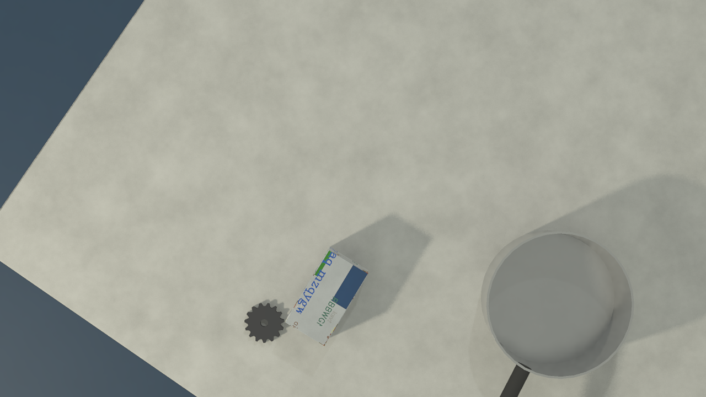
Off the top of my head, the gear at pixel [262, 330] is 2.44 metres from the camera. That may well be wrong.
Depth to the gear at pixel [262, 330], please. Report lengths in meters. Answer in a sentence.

The z-distance from the camera to the gear at pixel [262, 330] is 2.02 metres.

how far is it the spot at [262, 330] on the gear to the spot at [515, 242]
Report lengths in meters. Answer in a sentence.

A string stretched from the spot at [262, 330] on the gear to the spot at [515, 242] would measure 0.38 metres.

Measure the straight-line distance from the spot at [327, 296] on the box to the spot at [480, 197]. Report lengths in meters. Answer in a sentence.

The direct distance between the spot at [327, 296] on the box and the spot at [480, 197] works out to 0.27 metres.

